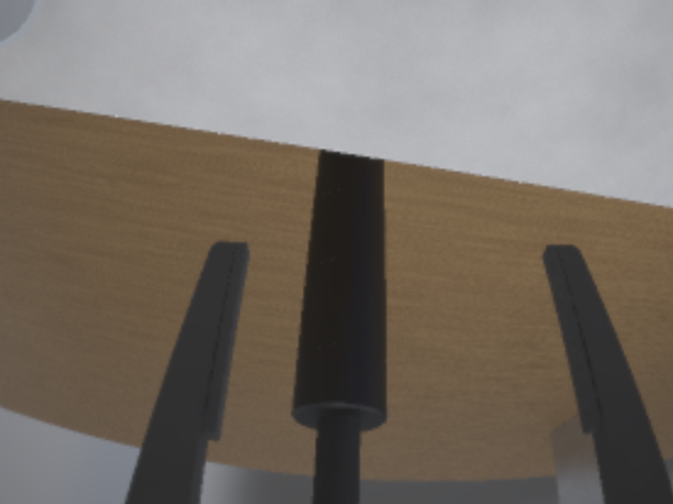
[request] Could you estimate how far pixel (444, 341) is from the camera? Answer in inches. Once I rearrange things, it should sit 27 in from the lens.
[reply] 73.8
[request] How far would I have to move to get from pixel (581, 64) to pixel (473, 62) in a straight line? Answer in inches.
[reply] 1.8
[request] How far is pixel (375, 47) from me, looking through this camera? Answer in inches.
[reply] 7
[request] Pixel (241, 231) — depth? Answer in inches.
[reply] 54.9
